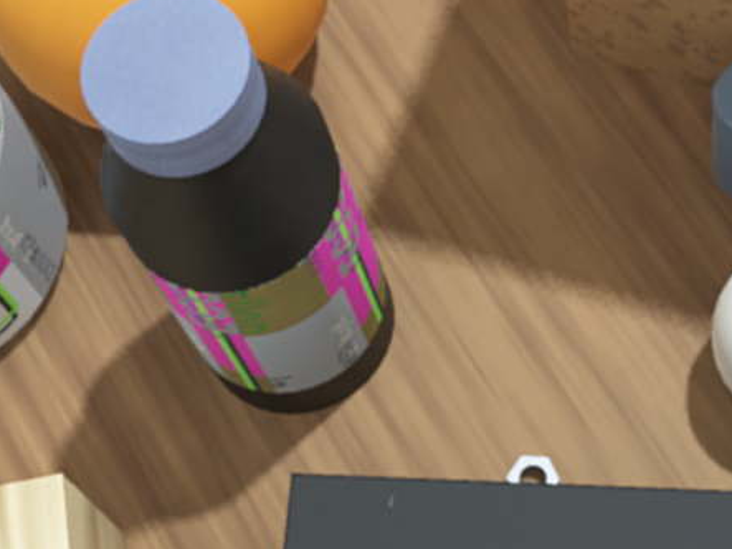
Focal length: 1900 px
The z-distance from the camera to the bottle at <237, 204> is 0.34m.
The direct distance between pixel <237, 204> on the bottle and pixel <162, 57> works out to 0.03m.
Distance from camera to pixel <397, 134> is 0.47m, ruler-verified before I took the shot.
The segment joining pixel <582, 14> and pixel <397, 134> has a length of 0.05m.
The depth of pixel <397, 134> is 0.47m.
